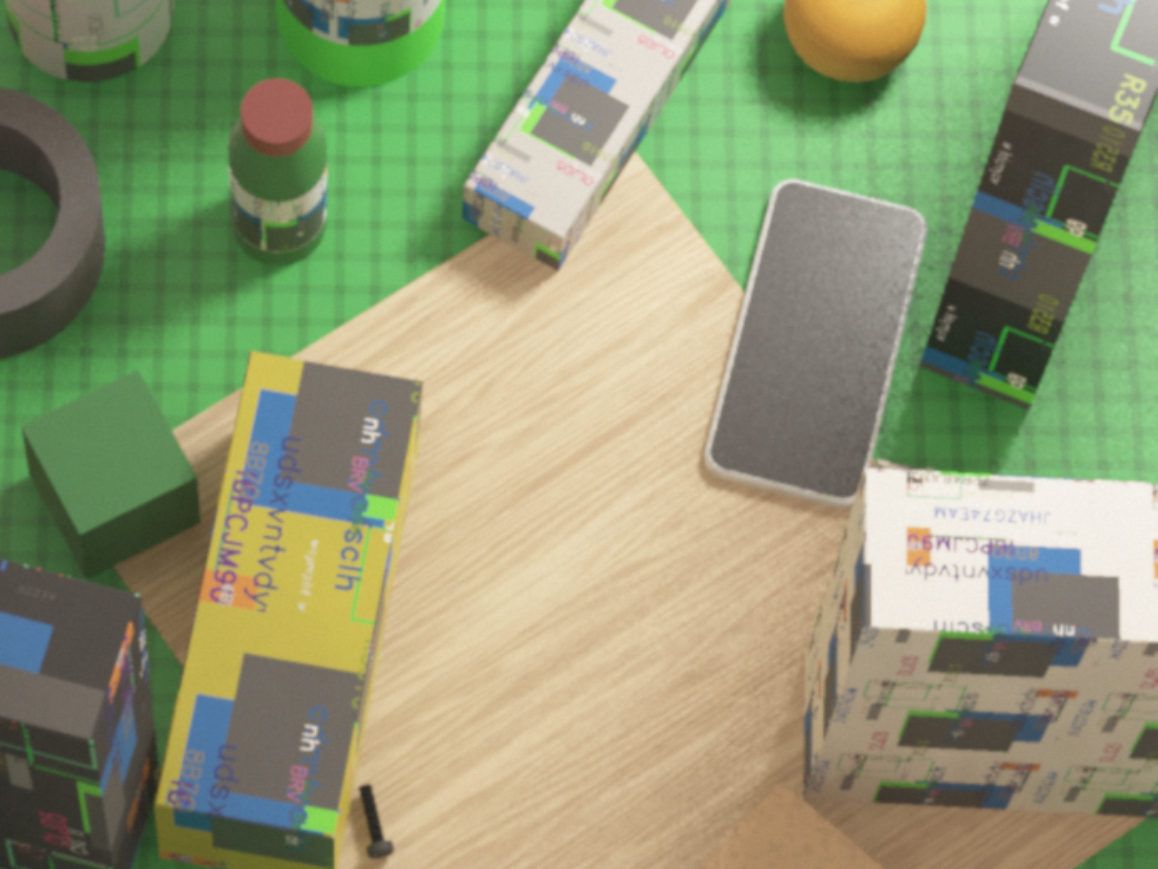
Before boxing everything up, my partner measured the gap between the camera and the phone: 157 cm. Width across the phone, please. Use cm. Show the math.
Depth = 157.0 cm (from the question)
Edges: (738, 324), (894, 363)
Size in pixels = √((894 − 738)² + (363 − 324)²) = 161 px
Focal length ≈ 4330 px
Actual size = depth × size in pixels / focal length = 157.0 × 161 / 4330 = 5.8 cm
